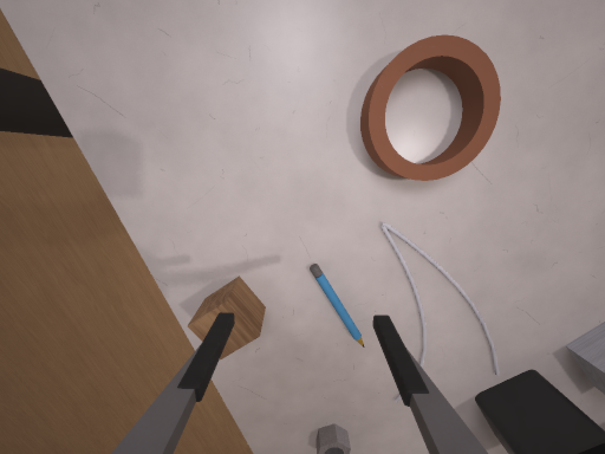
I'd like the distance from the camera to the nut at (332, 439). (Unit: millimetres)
286
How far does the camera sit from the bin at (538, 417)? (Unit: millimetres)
249
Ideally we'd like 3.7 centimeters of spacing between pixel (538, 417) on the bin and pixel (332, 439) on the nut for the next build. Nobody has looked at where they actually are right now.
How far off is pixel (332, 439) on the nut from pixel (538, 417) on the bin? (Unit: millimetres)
225
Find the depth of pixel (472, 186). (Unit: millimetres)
219
